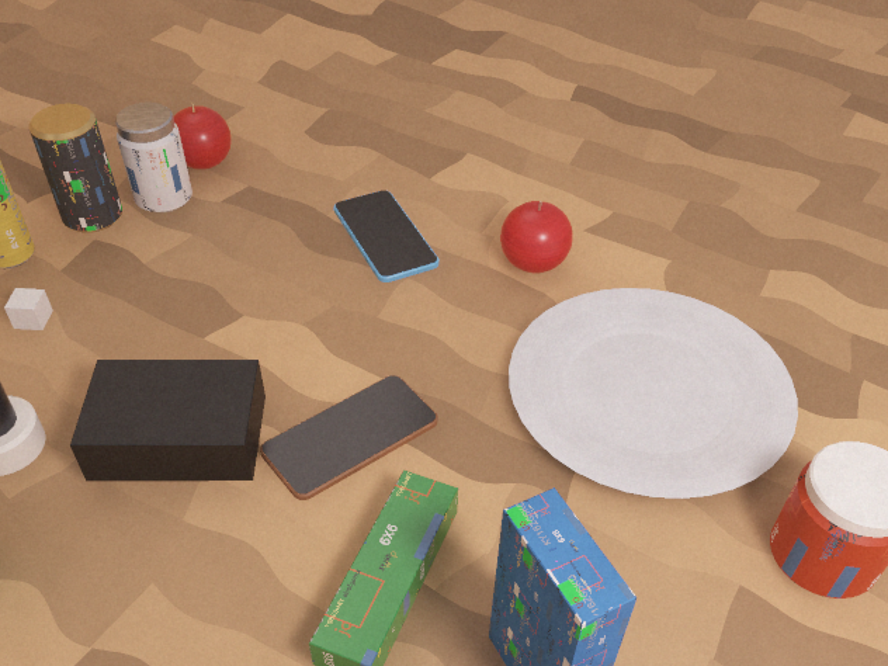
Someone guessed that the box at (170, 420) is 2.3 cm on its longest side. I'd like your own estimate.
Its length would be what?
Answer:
15.2 cm
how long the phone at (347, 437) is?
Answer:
15 cm
